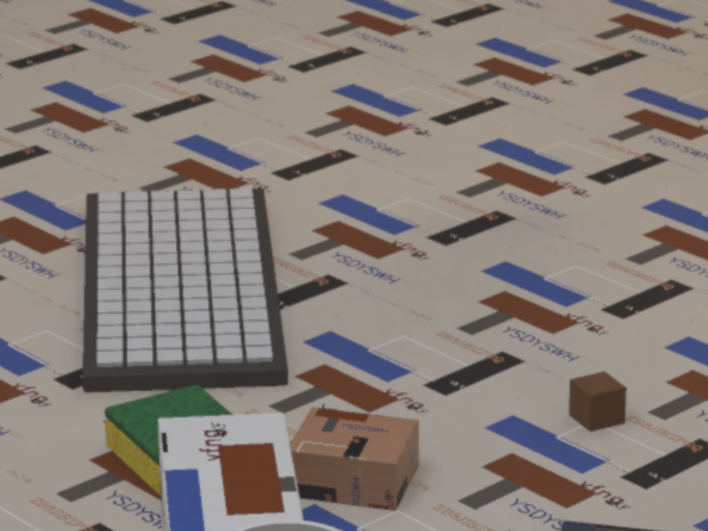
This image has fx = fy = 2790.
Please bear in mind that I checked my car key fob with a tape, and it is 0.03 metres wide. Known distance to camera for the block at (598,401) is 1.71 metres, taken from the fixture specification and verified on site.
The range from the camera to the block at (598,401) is 1.71 metres.
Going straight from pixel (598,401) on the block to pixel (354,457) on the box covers 0.18 metres.
